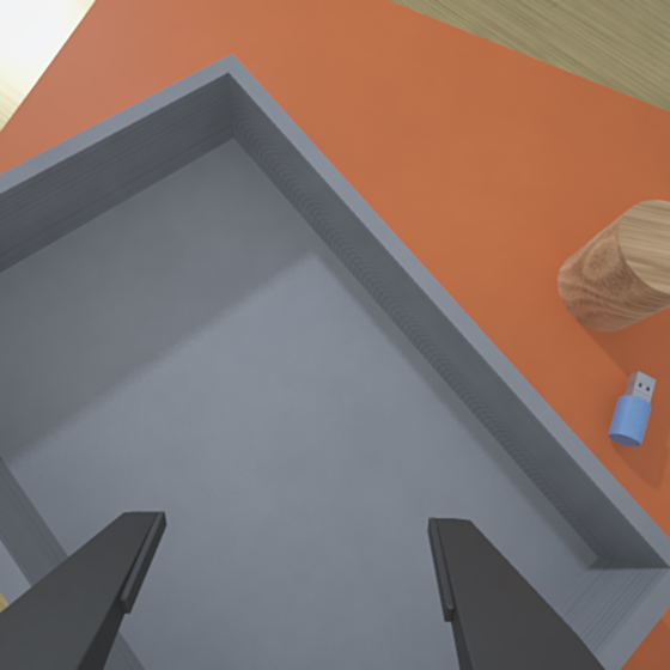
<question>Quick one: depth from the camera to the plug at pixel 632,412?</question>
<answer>215 mm.</answer>
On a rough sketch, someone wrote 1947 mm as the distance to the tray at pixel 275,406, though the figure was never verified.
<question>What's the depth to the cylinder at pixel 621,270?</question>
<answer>201 mm.</answer>
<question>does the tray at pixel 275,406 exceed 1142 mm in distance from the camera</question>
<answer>No.</answer>
